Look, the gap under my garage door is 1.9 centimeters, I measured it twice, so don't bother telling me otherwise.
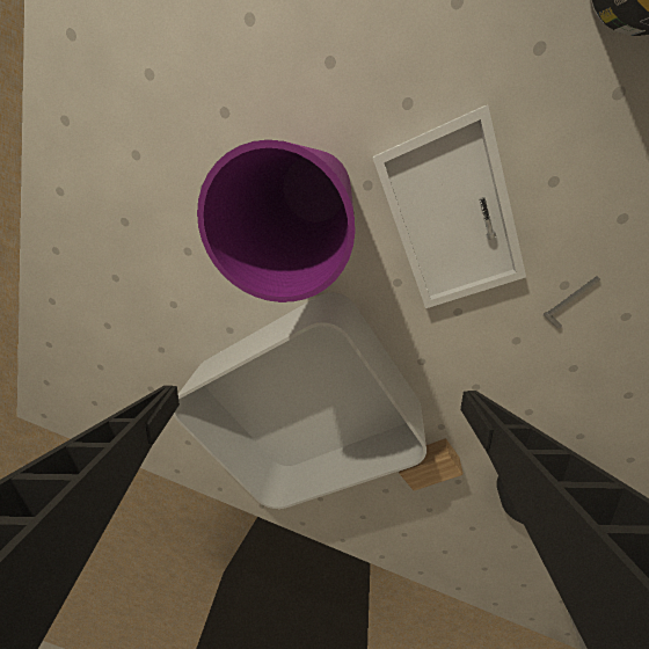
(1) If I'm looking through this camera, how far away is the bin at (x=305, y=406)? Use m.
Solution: I'd estimate 0.362 m.
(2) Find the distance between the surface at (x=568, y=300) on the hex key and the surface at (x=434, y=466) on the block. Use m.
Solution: 0.182 m
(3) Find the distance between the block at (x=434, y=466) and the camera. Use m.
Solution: Somewhere near 0.348 m.
